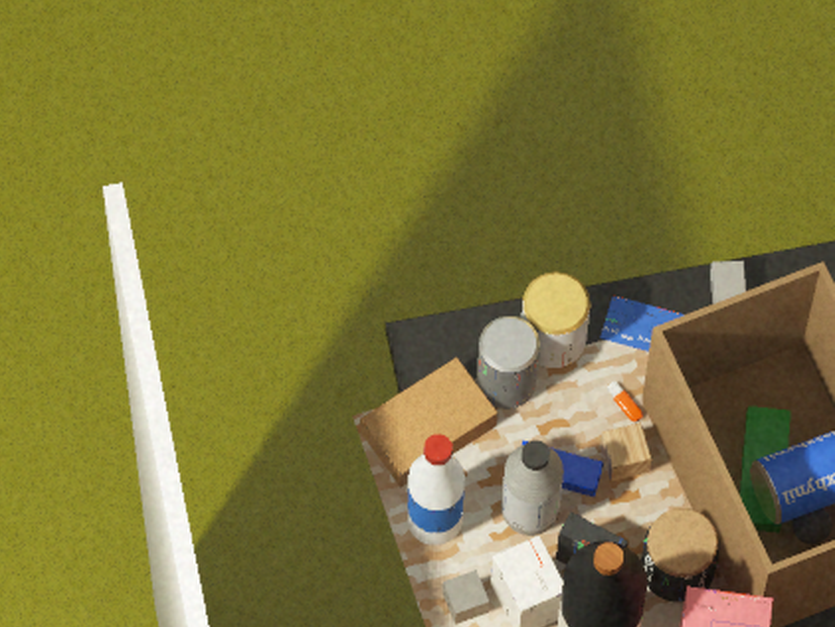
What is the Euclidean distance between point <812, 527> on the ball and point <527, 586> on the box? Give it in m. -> approx 0.33 meters
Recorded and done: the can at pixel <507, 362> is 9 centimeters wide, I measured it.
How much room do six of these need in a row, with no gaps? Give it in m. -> That would be 0.54 meters.
